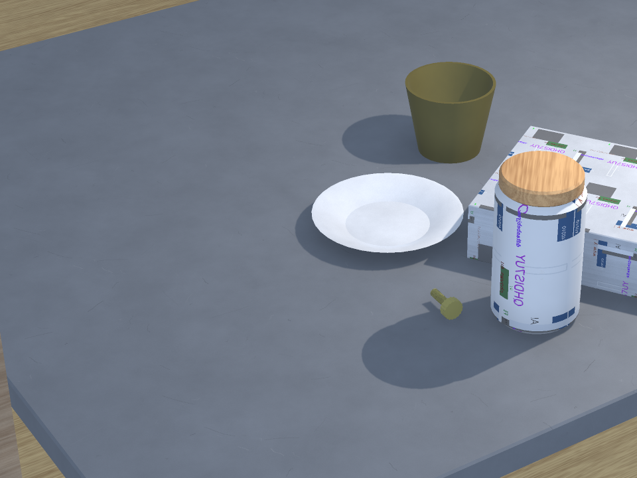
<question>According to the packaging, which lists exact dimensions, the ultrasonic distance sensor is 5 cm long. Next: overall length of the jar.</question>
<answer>That's around 16 cm.</answer>
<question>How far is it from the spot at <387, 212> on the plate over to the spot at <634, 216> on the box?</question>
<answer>Just about 25 cm.</answer>
